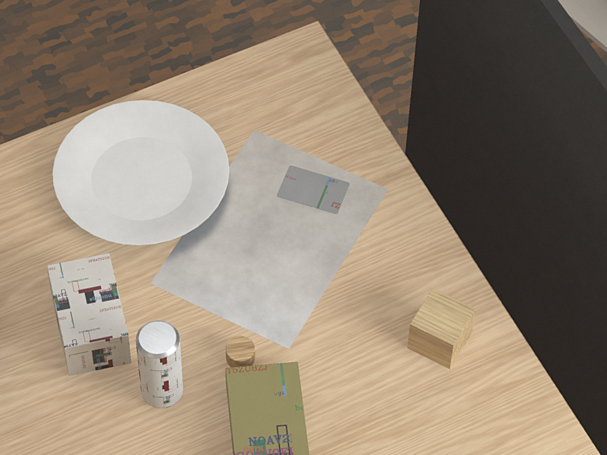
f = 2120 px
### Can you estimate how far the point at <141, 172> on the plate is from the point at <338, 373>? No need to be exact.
0.4 metres or so.

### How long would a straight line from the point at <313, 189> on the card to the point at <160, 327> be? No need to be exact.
About 0.4 metres, straight-line.

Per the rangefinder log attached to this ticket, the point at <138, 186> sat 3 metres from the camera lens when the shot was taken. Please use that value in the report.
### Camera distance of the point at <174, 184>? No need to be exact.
3 metres from the camera.

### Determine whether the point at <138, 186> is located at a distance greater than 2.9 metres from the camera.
Yep

